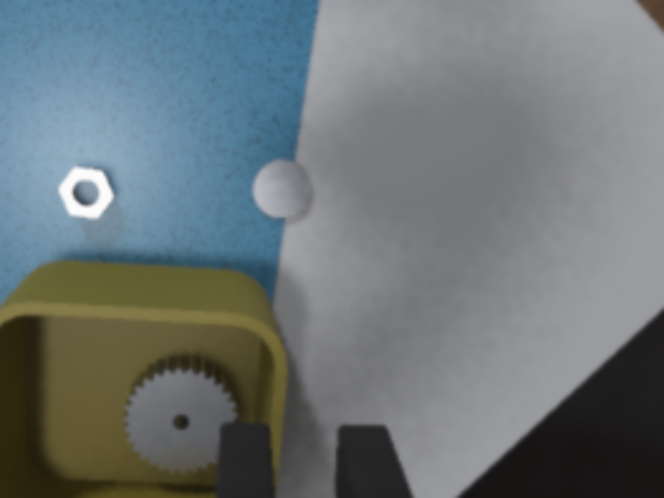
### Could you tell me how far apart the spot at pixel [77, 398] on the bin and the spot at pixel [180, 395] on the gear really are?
About 5.4 centimeters

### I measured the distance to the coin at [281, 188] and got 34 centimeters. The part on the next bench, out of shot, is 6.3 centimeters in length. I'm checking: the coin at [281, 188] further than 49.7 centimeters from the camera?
No

